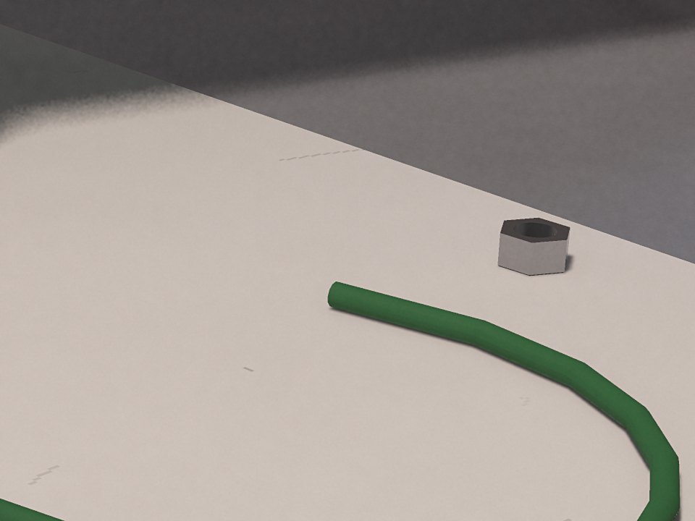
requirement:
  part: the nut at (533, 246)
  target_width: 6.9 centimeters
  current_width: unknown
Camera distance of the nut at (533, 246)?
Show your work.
Actual size ≈ 1.3 cm
Opposite edges: (499, 243), (567, 249)
Apparent size = sqrt((567 - 499)^2 + (249 - 243)^2) = 68 px
Focal length ≈ 2850 px
Depth = focal length * actual size / apparent size = 2850 * 1.3 / 68 = 54.5 cm
